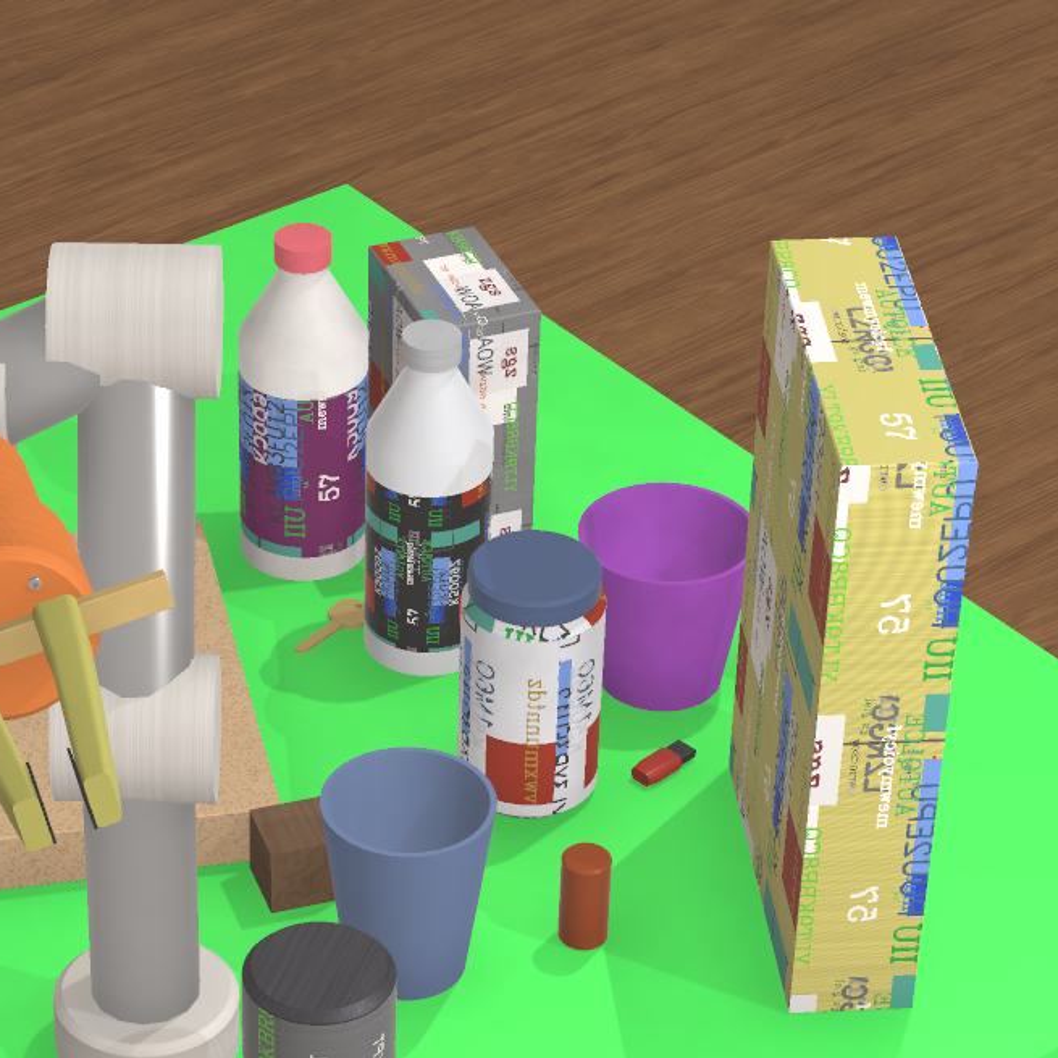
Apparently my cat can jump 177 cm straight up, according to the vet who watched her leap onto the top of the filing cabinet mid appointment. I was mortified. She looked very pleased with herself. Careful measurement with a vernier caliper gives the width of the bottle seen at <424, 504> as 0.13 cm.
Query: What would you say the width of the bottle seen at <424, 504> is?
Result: I think there's been a mix-up: it looks like 6 cm, not 0.13 cm.
